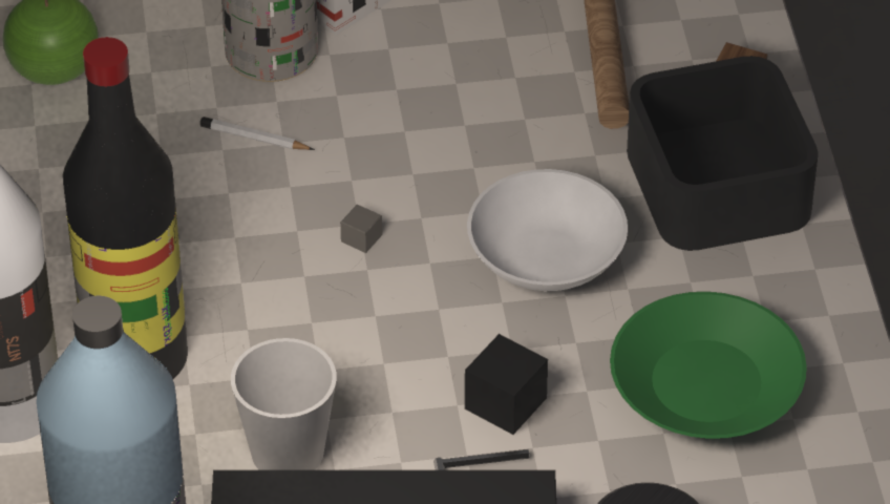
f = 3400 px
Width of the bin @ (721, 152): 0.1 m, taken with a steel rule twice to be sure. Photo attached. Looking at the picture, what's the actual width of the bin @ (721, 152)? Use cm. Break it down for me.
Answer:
True size ≈ 10.0 cm (from the question)
There's nothing to calculate: the width is 10.0 cm.
